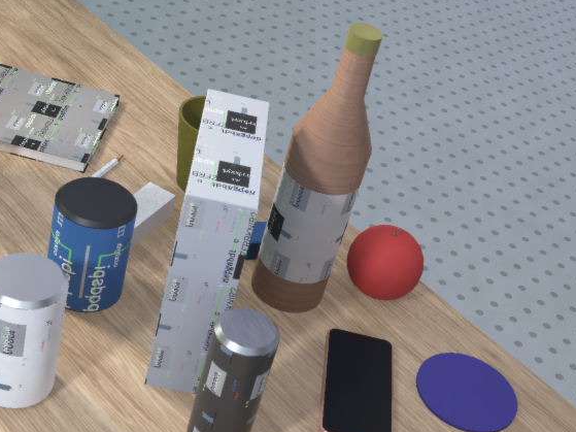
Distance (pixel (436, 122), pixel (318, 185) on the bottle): 221cm
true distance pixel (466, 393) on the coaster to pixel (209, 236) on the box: 34cm
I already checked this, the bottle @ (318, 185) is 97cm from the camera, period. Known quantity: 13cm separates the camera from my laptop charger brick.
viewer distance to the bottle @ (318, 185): 97cm
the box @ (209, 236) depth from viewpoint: 84cm
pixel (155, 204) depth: 111cm
